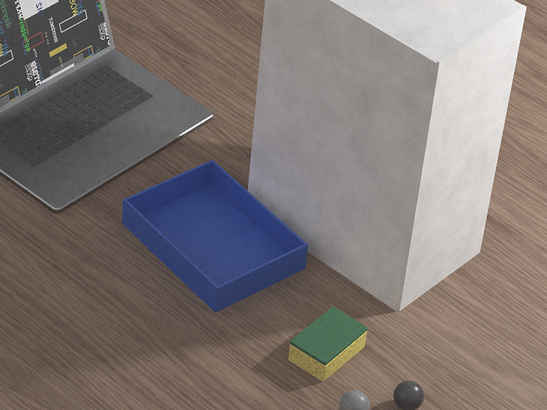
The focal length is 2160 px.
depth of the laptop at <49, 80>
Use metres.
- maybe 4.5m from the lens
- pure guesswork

3.51

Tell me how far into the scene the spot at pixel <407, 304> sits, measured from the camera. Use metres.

3.2

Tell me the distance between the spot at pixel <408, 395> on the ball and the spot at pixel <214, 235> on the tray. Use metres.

0.44

